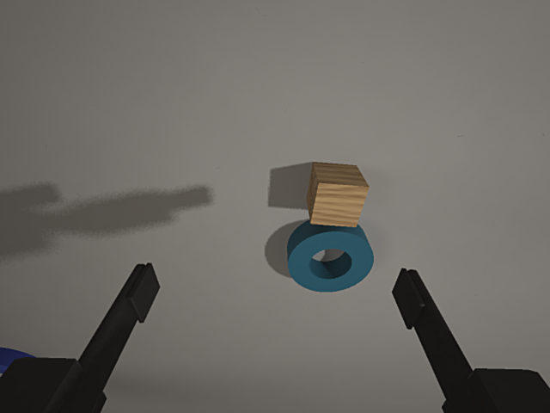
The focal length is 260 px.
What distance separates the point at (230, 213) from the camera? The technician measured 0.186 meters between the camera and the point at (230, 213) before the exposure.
0.186 meters
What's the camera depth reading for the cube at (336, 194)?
0.144 meters
